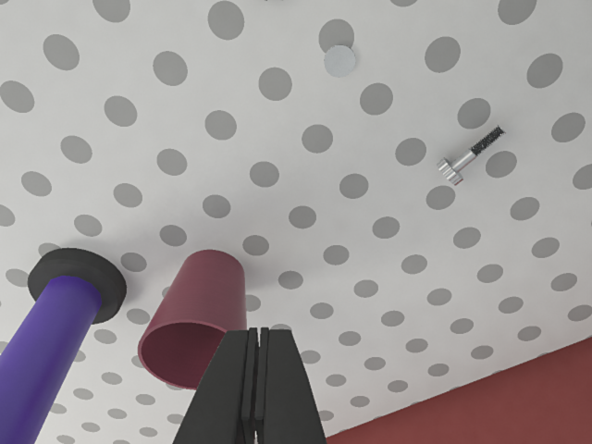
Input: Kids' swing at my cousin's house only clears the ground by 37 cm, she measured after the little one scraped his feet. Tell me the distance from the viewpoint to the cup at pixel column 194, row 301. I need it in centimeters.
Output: Maybe 35 cm.
